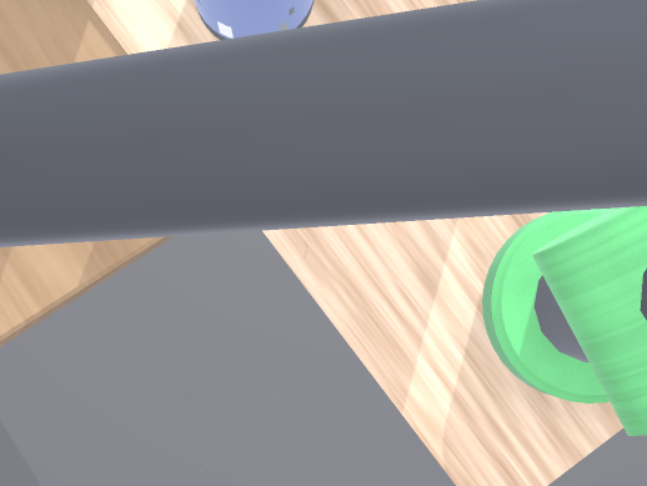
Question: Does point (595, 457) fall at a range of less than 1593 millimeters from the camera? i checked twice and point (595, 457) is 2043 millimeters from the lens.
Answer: nope

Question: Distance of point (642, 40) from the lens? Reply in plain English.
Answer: The depth is 376 millimeters.

